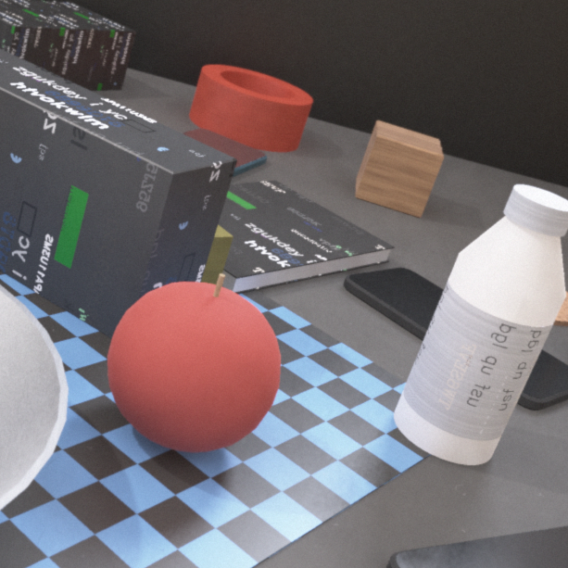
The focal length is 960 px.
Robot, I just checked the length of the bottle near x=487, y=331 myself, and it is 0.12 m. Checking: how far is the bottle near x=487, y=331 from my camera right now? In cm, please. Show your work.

Actual size ≈ 12.0 cm (given)
Edges: (431, 453), (549, 193)
Size in pixels = √((549 − 431)² + (453 − 193)²) = 286 px
Distance from the camera = focal length × actual size ÷ size in pixels = 960 × 12.0 ÷ 286 = 40.3 cm
